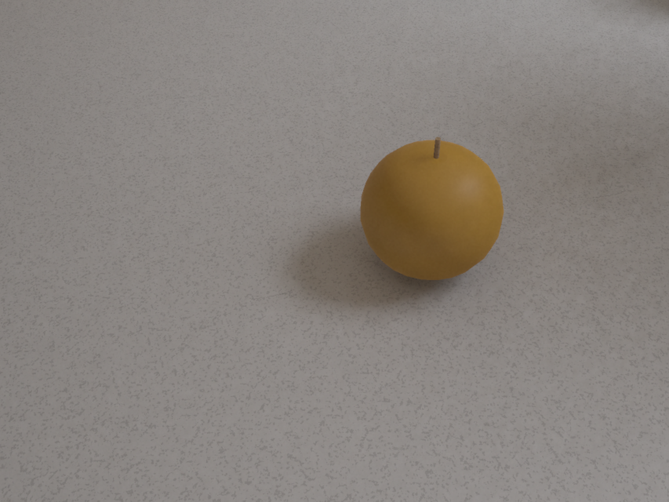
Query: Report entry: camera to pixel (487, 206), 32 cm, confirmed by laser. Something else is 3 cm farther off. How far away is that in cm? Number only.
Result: 35
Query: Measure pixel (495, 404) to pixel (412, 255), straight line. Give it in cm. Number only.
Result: 8.3
